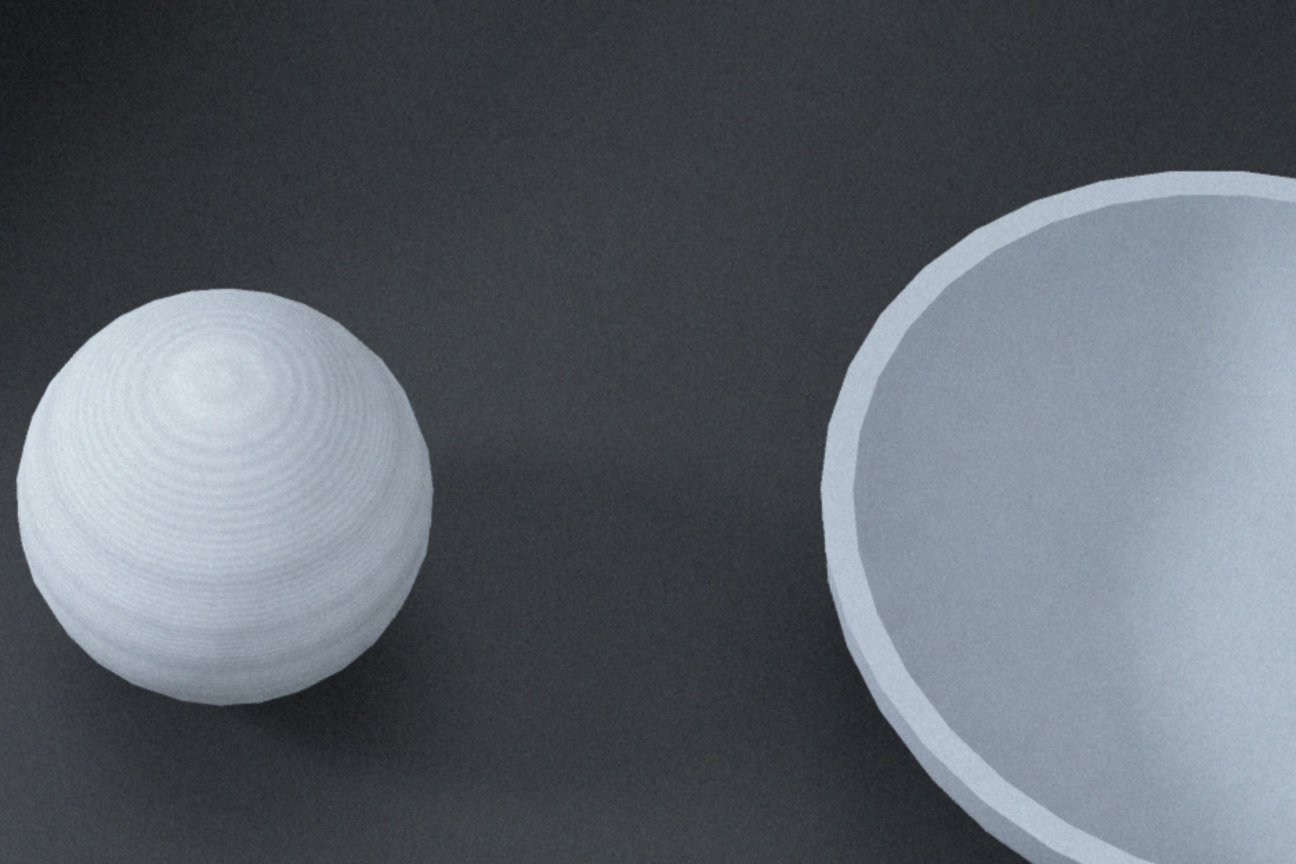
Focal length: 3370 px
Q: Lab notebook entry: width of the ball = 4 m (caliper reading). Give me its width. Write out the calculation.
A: 4 m can't be right, so I'll go by the picture.
Depth: about 31.5 cm
Edges: (18, 496), (431, 496)
Apparent size = 431 - 18 = 413 px
Actual size = depth * apparent size / focal length = 31.5 * 413 / 3370 = 3.9 cm
